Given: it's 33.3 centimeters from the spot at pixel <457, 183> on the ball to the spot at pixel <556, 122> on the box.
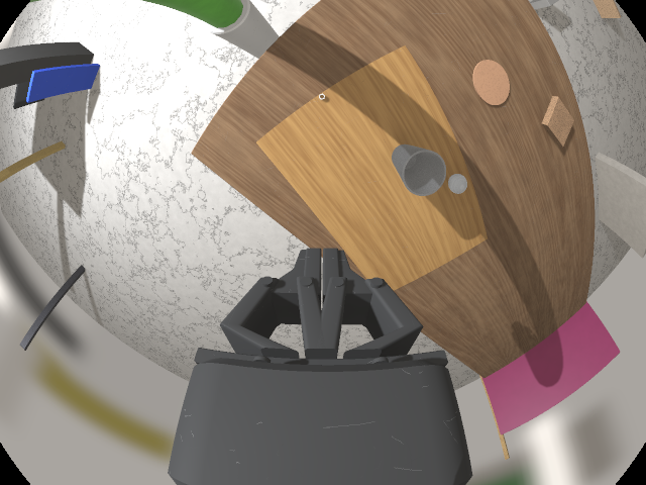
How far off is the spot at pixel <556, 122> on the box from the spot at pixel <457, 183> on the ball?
33.3 centimeters
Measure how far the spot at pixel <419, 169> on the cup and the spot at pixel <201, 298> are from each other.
210.6 centimeters
